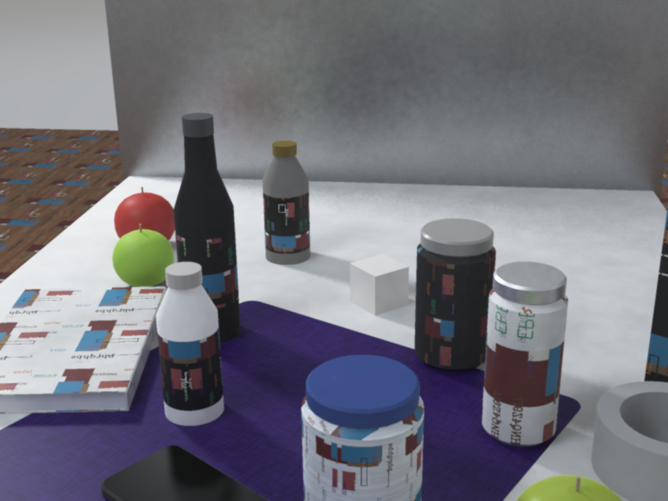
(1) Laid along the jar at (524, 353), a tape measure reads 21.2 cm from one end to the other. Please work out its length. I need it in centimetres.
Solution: 21.2 cm.
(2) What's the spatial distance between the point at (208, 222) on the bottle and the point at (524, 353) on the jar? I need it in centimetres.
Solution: Approx. 46.9 cm.
